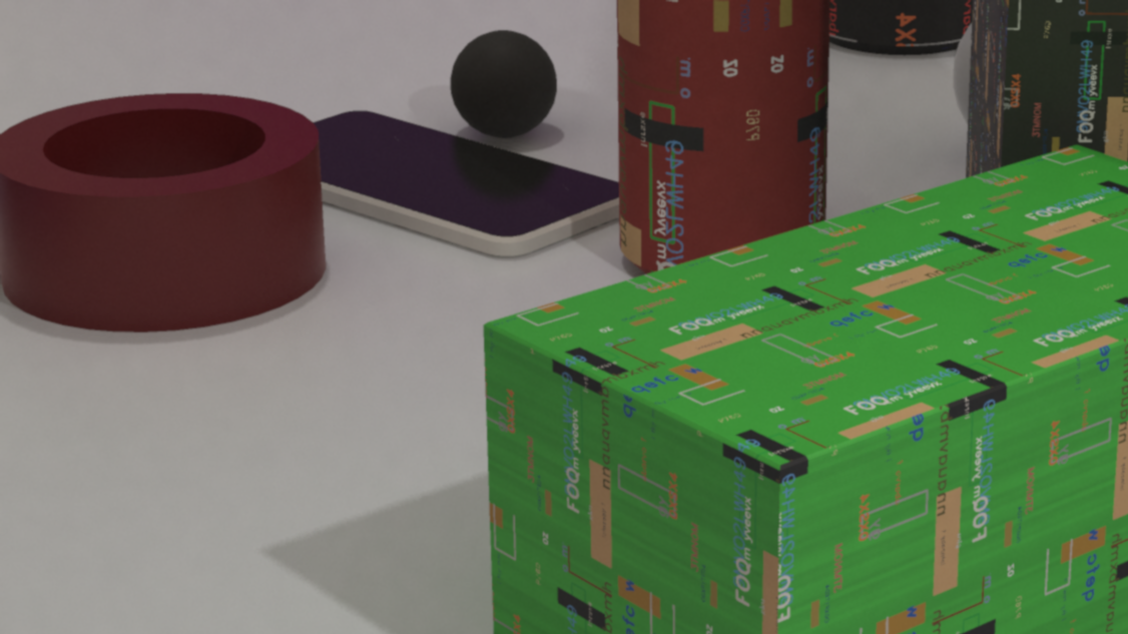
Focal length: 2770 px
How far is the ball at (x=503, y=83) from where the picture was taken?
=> 1086 mm.
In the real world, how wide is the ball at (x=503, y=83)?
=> 42 mm.
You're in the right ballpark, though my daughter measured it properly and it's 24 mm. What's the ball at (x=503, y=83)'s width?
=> 24 mm.
